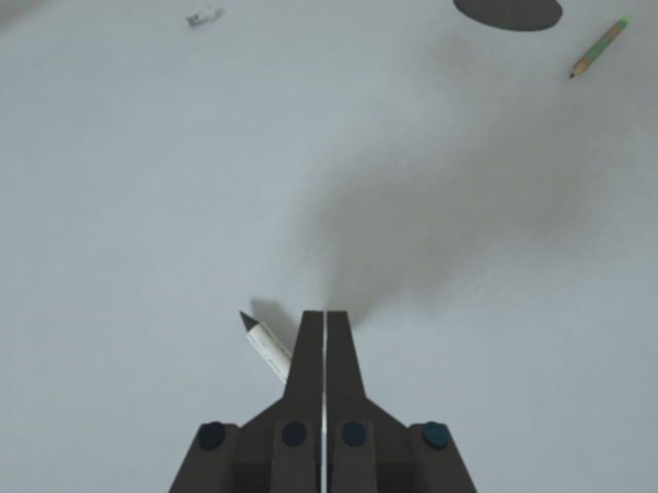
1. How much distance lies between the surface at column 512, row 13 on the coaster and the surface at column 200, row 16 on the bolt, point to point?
27 centimeters
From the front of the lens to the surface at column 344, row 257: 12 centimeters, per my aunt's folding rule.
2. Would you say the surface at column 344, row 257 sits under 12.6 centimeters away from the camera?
Yes
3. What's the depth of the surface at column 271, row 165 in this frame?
14.5 centimeters
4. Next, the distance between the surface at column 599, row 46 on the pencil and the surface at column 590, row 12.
8.3 centimeters
